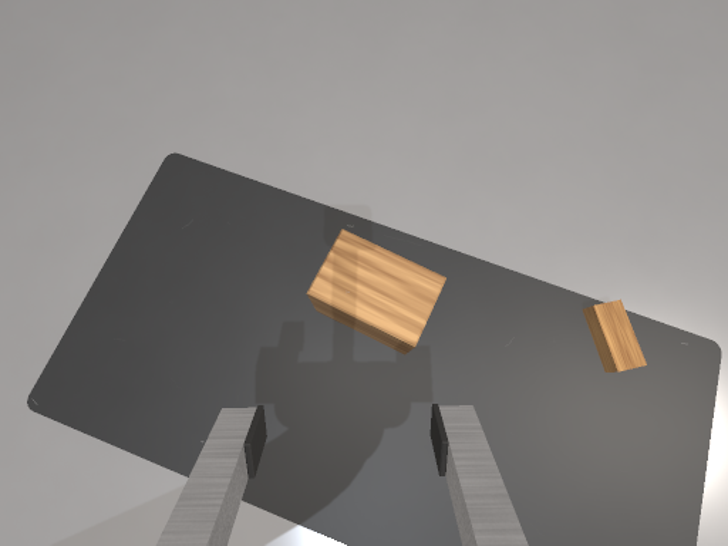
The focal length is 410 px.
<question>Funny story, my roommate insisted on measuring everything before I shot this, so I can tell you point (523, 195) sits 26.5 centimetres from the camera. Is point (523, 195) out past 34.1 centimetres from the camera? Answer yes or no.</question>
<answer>no</answer>
